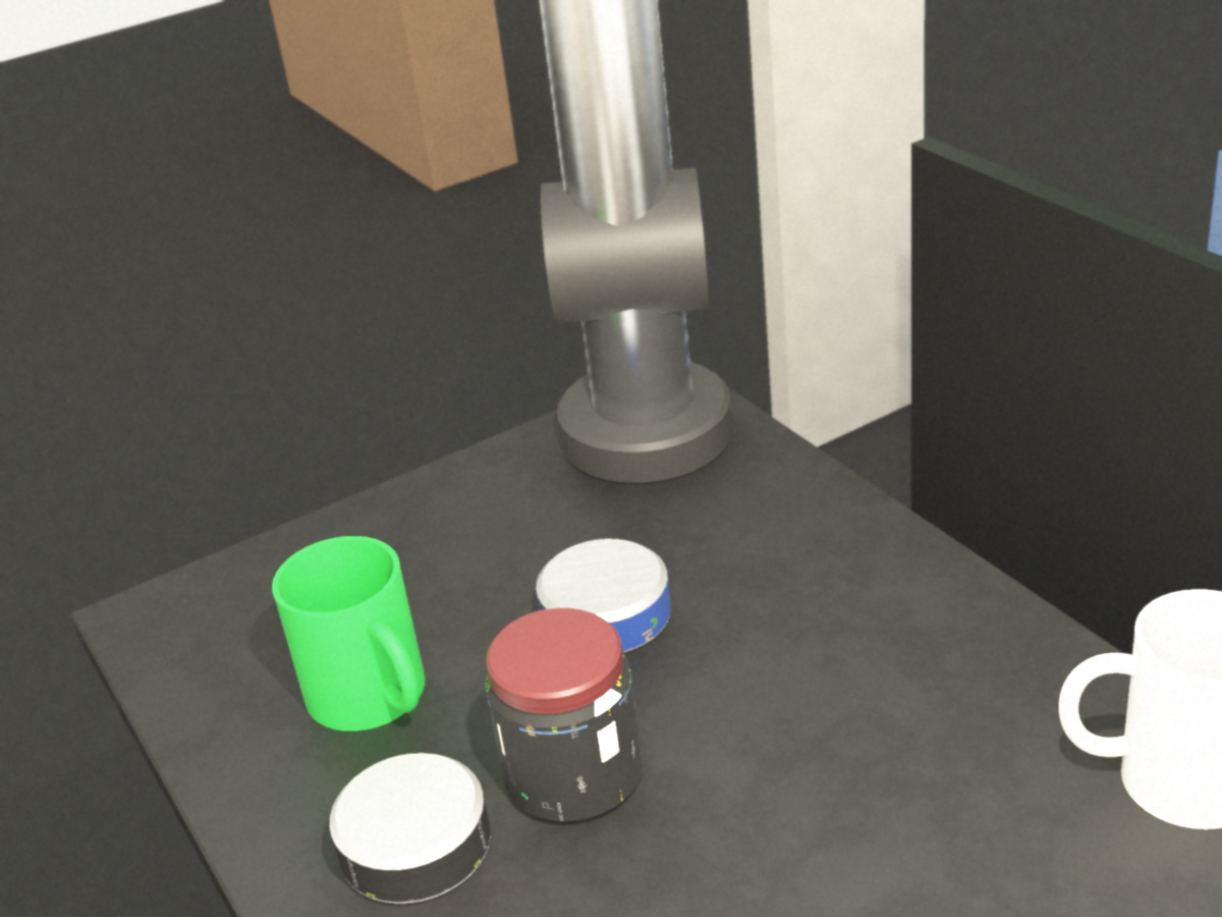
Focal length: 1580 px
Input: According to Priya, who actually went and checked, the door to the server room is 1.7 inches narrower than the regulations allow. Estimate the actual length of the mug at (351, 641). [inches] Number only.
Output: 5
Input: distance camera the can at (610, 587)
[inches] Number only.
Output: 40
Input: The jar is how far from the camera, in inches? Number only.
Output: 33
